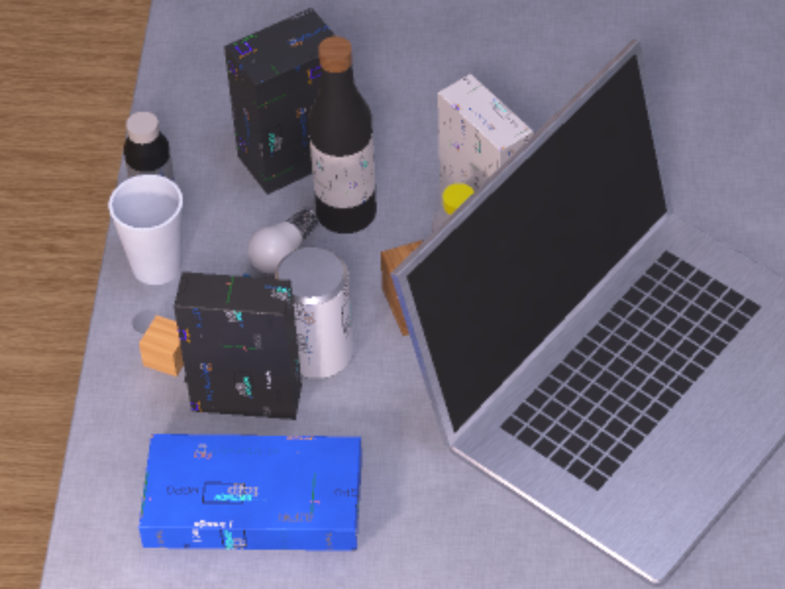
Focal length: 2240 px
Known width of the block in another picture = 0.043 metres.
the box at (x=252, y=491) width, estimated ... 0.1 metres
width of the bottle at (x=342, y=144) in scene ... 0.06 metres
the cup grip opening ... 0.06 metres
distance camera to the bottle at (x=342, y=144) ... 2.1 metres
